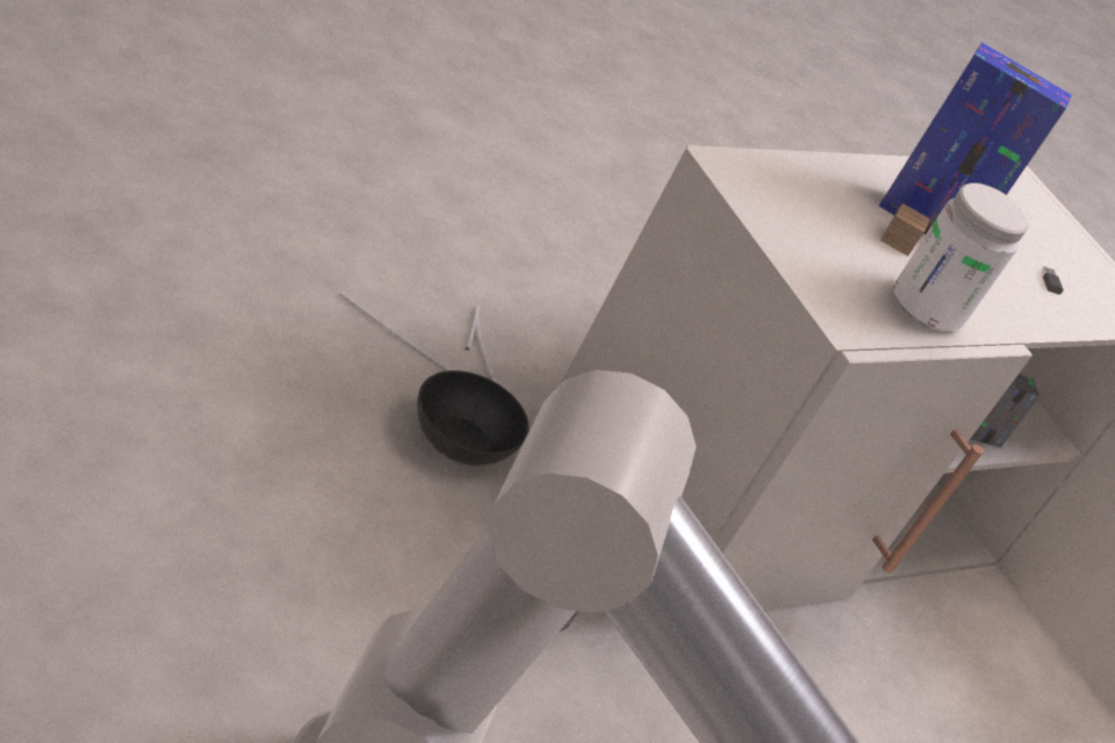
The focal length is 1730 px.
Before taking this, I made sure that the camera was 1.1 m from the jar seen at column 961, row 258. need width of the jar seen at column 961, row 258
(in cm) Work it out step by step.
Depth ≈ 110.0 cm (from the question)
Opposite edges: (925, 234), (994, 280)
Span in the image = √((994 - 925)² + (280 - 234)²) = 83 px
Physical span = depth · span in the image / focal length = 110.0 · 83 / 1730 = 5.3 cm
